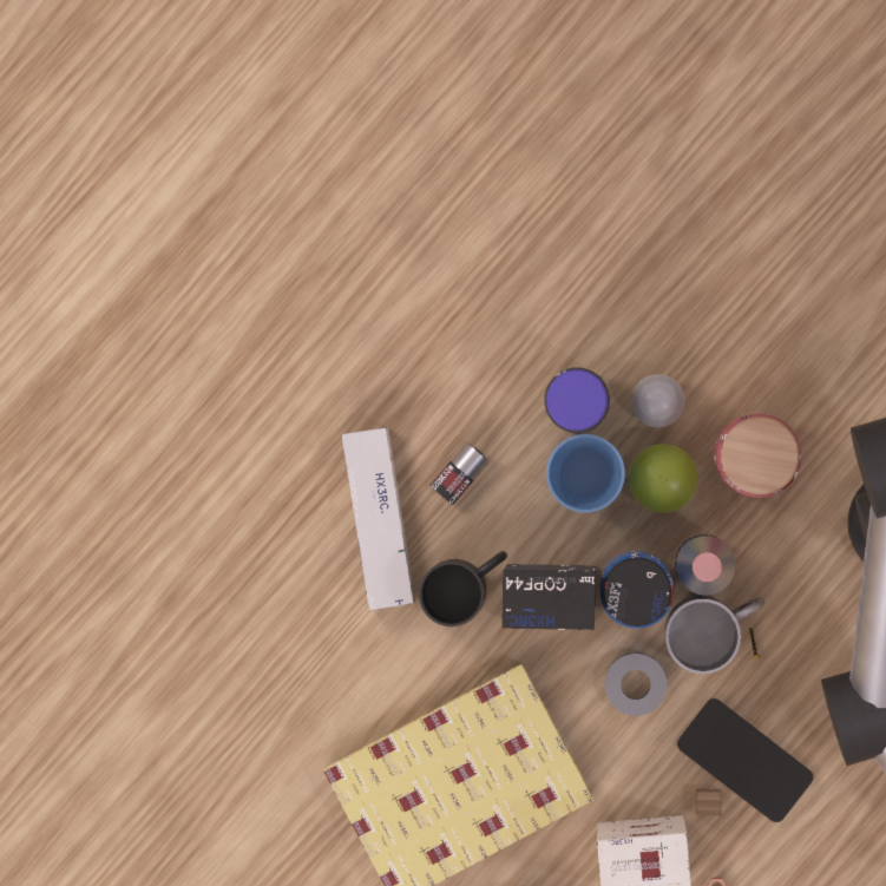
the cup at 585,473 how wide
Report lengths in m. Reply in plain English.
roughly 0.08 meters
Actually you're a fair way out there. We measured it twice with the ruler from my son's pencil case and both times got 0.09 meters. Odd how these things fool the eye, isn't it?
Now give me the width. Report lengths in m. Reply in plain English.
I'll go with the given 0.09 meters.
